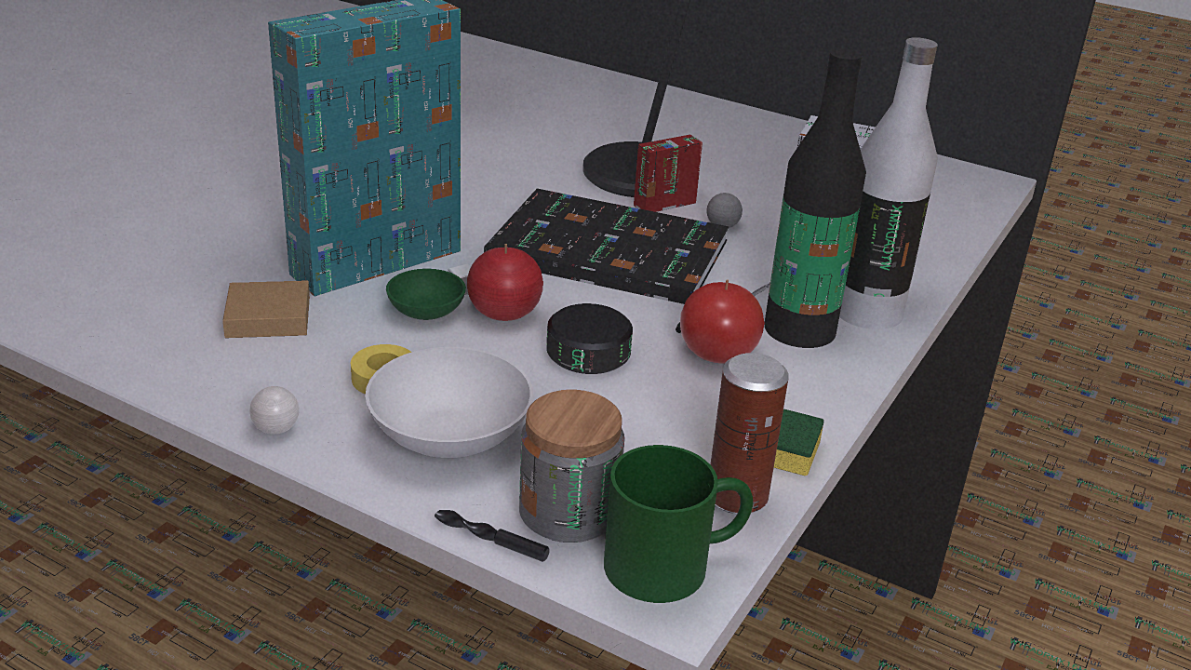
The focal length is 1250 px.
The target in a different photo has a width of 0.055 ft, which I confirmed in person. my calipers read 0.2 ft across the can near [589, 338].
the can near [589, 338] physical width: 0.2 ft
